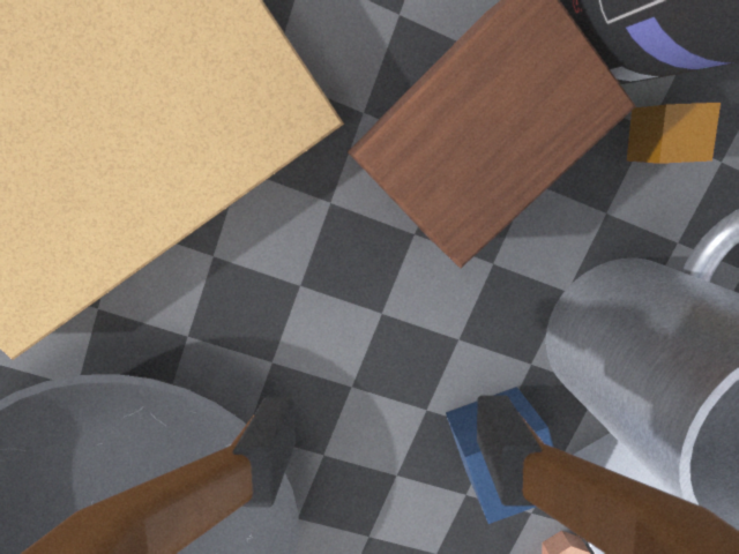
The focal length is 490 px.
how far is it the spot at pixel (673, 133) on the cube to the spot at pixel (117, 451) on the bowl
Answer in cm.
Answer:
24.8 cm
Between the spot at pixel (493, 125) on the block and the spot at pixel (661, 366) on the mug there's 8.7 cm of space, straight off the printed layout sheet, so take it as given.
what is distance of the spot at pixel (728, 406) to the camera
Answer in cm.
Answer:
18.9 cm
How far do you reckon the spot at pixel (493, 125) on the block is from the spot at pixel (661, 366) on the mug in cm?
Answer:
8.7 cm
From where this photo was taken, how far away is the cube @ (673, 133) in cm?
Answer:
17.5 cm
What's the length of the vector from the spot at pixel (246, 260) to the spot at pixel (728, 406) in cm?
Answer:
19.4 cm
